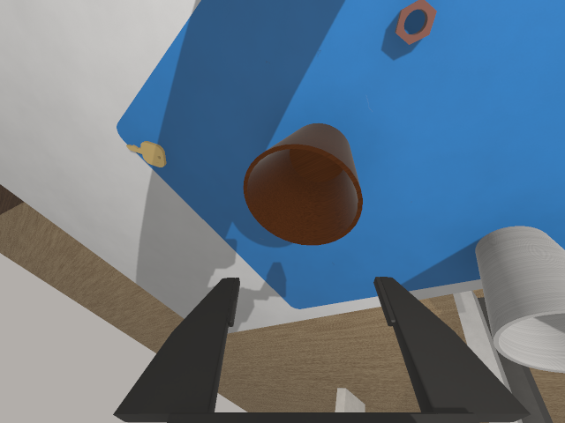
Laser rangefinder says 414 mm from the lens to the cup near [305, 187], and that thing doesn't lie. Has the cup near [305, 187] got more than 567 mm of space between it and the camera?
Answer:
No.
